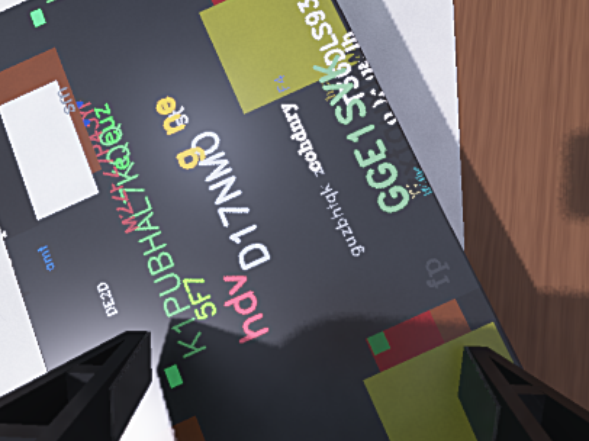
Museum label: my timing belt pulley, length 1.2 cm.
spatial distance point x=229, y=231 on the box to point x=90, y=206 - 4 cm
